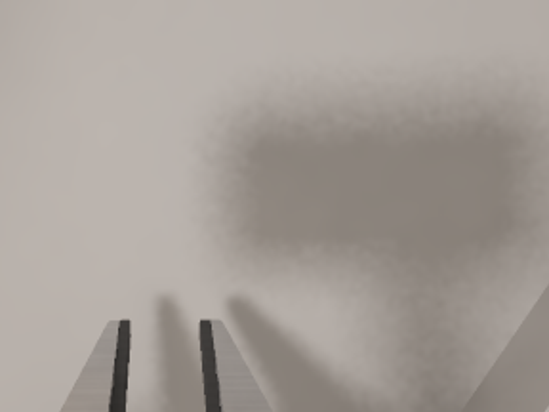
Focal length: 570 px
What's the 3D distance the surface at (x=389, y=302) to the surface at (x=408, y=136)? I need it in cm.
approximately 3.8 cm

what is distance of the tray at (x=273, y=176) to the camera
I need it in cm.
approximately 13.8 cm

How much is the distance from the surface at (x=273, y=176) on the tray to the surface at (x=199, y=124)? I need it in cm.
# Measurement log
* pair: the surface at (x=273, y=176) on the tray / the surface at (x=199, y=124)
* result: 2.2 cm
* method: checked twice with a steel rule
2.2 cm

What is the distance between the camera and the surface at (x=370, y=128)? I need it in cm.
approximately 13.9 cm

